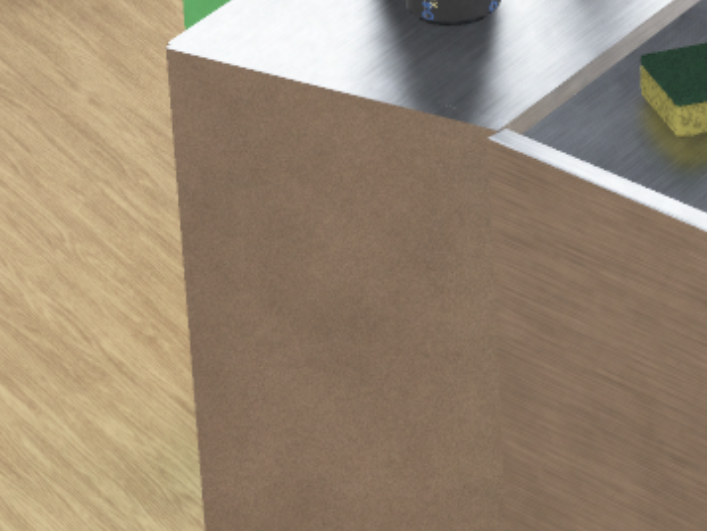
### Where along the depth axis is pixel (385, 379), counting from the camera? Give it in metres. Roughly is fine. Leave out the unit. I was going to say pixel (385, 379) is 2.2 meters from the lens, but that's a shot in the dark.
2.7

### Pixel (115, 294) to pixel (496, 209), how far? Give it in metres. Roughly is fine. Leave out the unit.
2.8

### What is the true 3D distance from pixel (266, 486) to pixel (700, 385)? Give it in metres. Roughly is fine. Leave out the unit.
0.4

